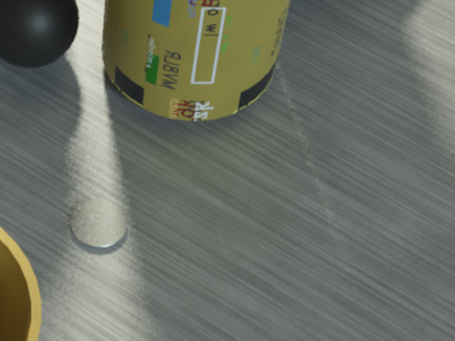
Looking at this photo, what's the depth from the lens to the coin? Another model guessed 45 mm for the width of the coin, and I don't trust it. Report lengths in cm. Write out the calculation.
Physical size ≈ 2.1 cm
Edges: (70, 223), (127, 223)
Size in the image = 127 - 70 = 57 px
Focal length ≈ 1520 px
Distance = focal length * physical size / size in the image = 1520 * 2.1 / 57 = 56.0 cm
